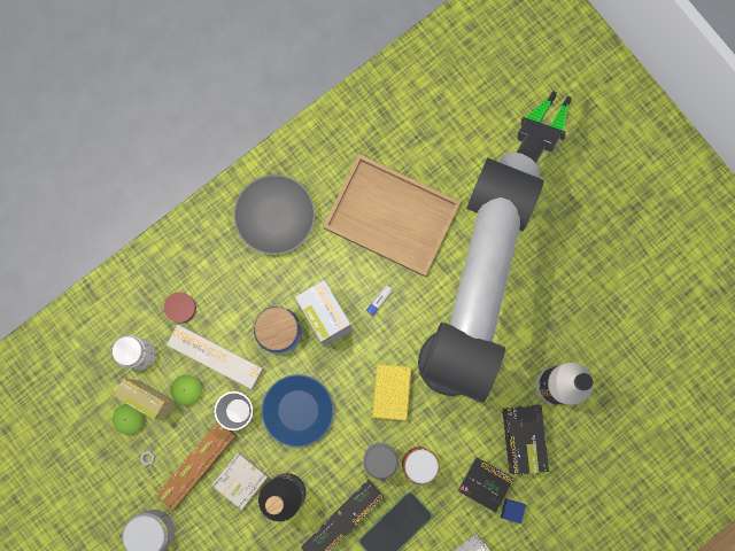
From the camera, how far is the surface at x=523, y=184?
Approximately 197 cm.

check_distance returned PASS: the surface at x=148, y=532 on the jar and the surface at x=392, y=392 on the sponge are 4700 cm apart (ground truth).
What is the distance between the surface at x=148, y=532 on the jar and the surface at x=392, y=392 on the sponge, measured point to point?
Roughly 53 cm. The 4700 cm figure must have the wrong number or unit.

